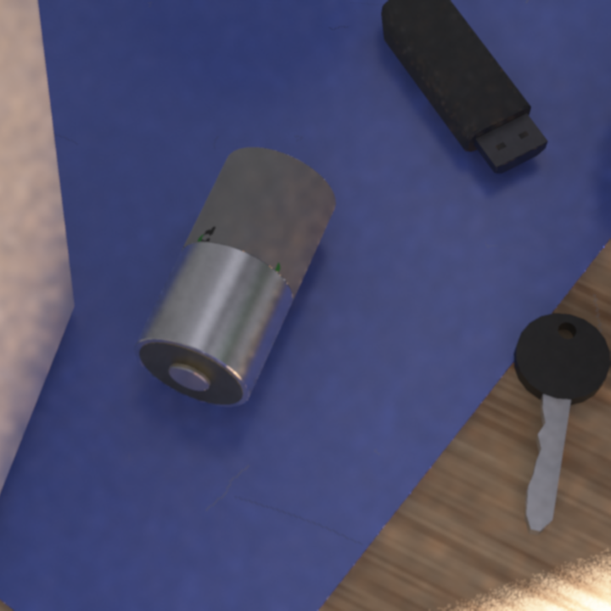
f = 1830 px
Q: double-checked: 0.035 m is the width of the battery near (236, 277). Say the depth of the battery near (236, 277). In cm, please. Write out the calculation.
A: Real span = 3.5 cm (given)
Opposite edges: (182, 249), (291, 302)
Span in pixels = √((291 - 182)² + (302 - 249)²) = 121 px
Distance = focal length × real span / span in pixels = 1830 × 3.5 / 121 = 52.9 cm
